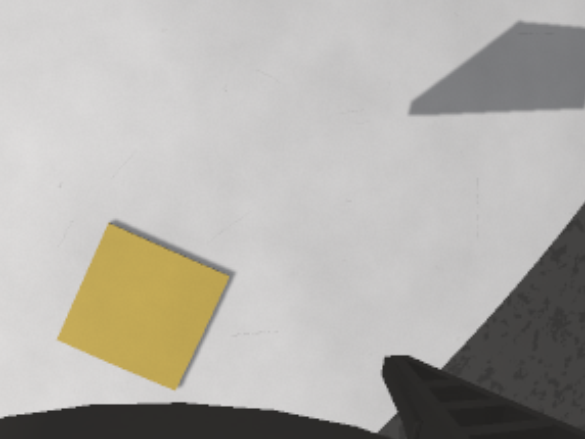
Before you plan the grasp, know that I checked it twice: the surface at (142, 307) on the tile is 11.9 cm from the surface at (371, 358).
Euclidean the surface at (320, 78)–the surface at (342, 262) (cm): 9.1
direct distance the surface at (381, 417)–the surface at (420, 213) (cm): 10.8
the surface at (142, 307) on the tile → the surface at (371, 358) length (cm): 11.9
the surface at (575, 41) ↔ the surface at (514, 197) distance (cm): 9.6
